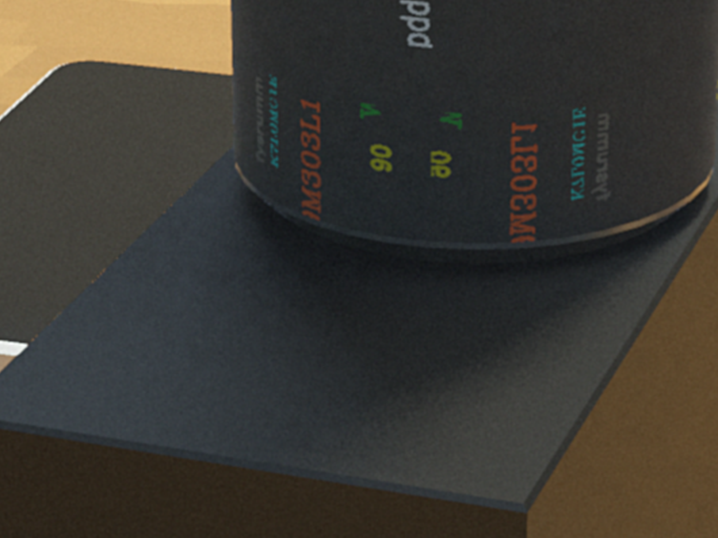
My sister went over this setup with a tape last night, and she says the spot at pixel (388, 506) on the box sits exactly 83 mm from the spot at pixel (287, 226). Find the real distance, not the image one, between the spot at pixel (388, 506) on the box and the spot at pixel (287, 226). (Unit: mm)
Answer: 83
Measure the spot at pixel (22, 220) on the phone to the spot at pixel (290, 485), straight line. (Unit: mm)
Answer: 271
